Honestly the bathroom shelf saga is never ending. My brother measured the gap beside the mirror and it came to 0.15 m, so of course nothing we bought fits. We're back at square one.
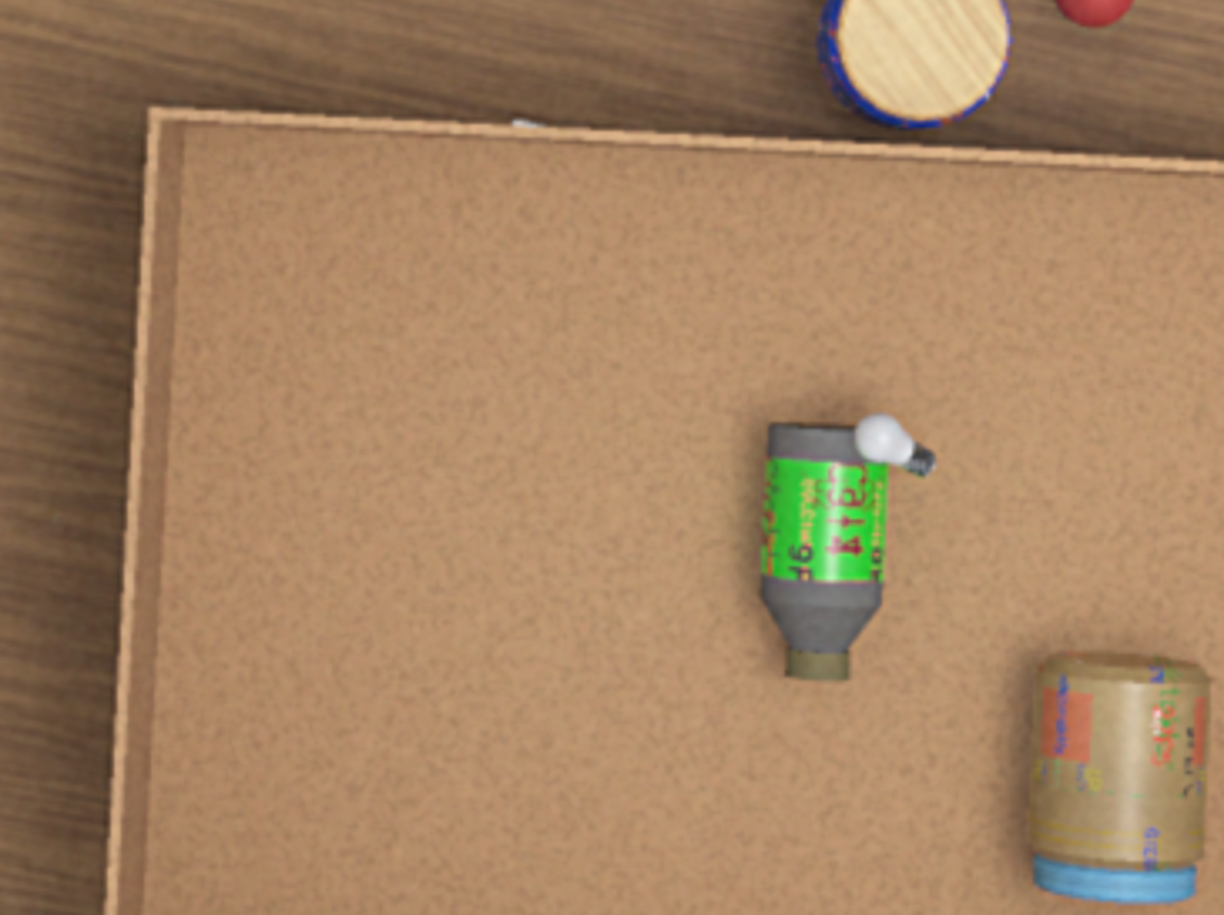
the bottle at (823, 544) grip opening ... 0.06 m
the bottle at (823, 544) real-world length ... 0.12 m
